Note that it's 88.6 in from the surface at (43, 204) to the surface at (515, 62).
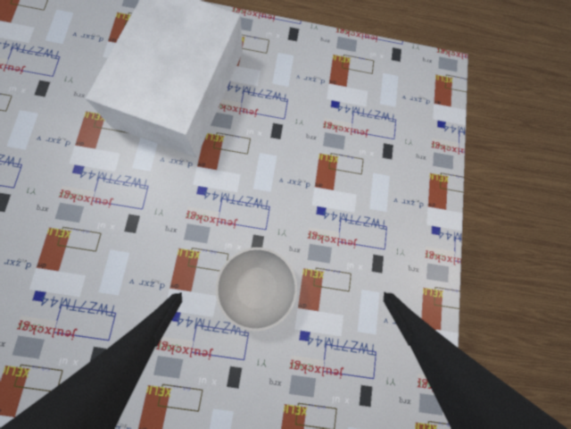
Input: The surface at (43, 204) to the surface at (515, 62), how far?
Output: 88.6 in
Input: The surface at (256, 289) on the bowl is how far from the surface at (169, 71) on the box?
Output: 13.3 in
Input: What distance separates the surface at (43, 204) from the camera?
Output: 19.5 in
